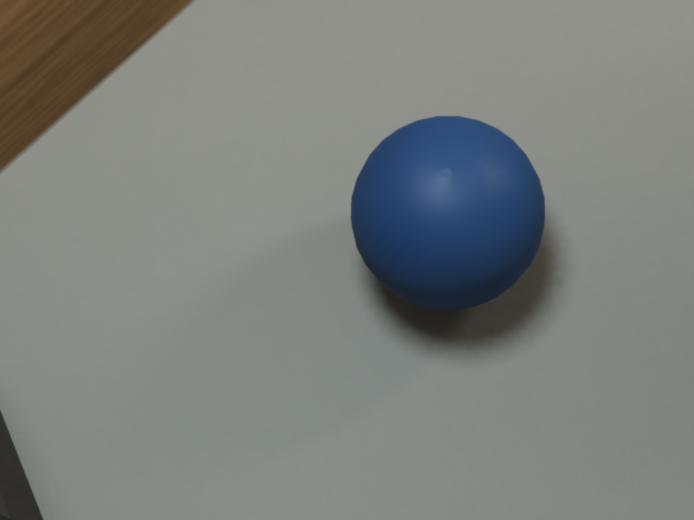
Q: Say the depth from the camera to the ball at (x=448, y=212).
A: About 0.741 m.
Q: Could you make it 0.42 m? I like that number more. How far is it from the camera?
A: About 0.741 m.
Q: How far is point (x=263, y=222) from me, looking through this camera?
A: About 0.813 m.
